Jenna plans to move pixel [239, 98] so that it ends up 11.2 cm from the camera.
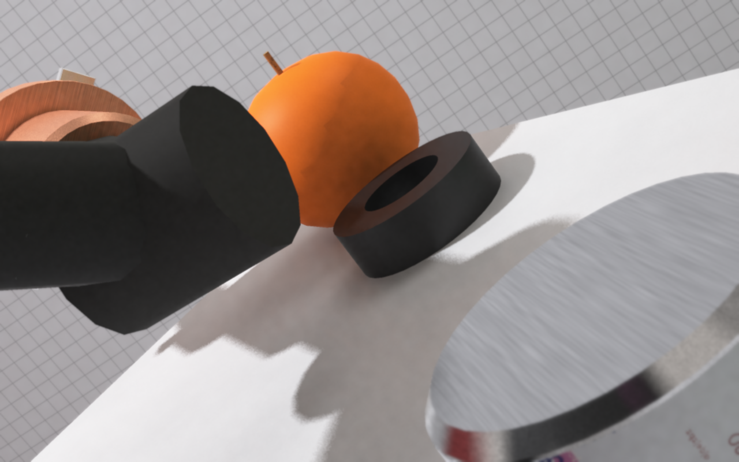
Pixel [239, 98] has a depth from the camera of 270 cm.
